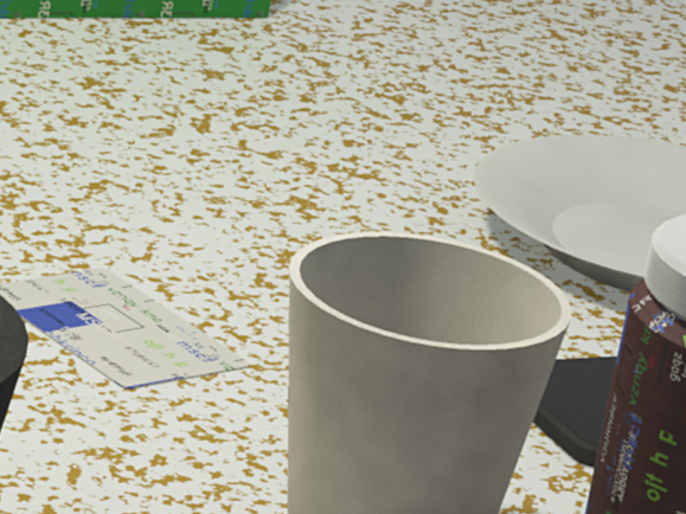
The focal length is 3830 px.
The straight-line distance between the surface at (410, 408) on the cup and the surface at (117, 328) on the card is 20.7 cm.
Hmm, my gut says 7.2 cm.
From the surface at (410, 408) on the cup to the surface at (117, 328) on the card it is 20.7 cm.
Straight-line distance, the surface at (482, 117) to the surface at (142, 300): 27.7 cm.
